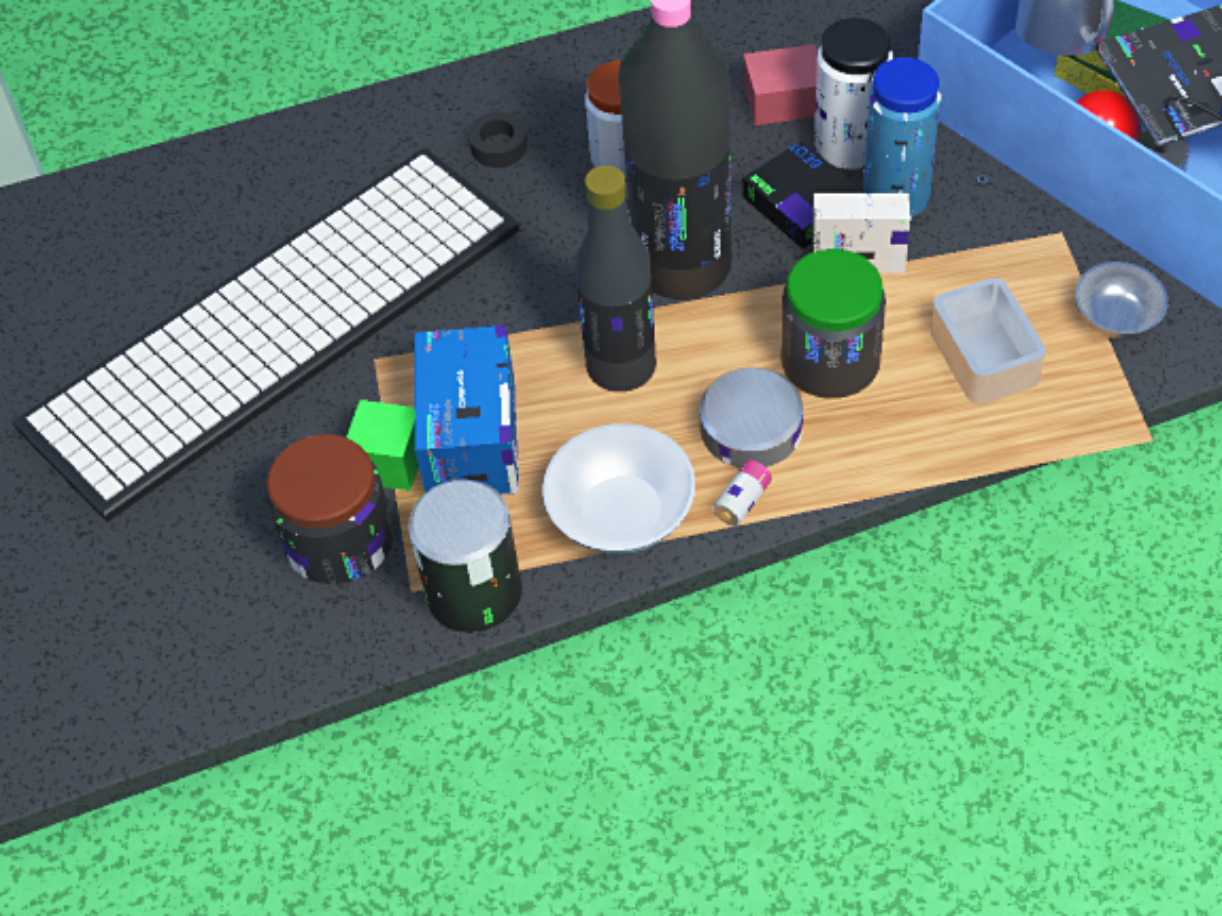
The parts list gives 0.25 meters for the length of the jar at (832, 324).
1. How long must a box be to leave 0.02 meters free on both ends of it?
0.29 meters
